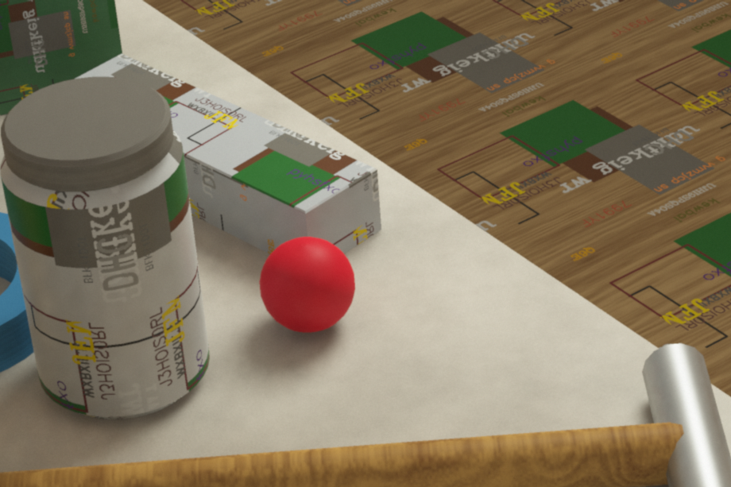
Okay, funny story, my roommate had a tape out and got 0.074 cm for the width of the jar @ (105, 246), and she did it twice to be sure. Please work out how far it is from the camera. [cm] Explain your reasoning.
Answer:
0.074 cm can't be right, so I'll go by the picture.
True size: about 7.4 cm
Endpoints: (16, 259), (193, 236)
Size in the image = sqrt((193 - 16)^2 + (259 - 236)^2) = 178 px
Focal length: about 2250 px
Distance = focal length * true size / size in the image = 2250 * 7.4 / 178 = 93.5 cm
